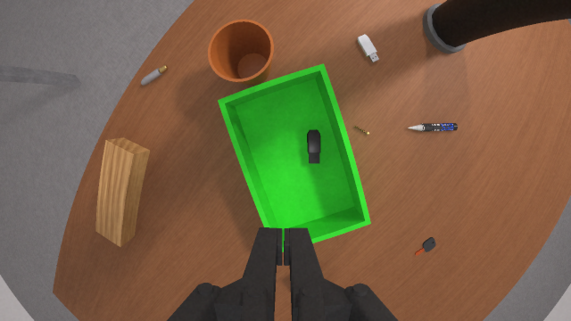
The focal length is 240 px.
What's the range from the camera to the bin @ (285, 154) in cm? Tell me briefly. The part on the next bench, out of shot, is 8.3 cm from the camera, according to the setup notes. About 34.6 centimetres from the camera.
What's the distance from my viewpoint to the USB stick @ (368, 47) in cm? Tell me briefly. Its depth is about 31.4 centimetres.
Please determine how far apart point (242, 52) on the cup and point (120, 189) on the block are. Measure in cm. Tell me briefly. Somewhere around 27.8 centimetres.
